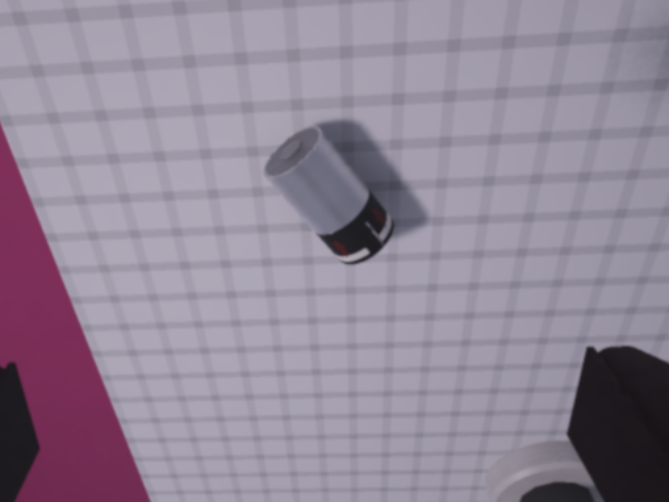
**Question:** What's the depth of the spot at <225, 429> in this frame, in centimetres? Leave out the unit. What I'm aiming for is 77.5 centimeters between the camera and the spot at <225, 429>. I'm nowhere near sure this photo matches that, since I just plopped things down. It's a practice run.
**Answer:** 43.1

